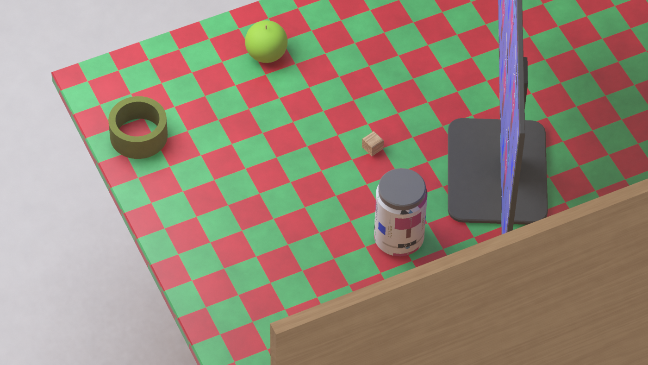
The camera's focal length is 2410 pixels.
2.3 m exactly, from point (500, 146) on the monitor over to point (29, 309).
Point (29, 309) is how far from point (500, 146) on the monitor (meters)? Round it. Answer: 2.3
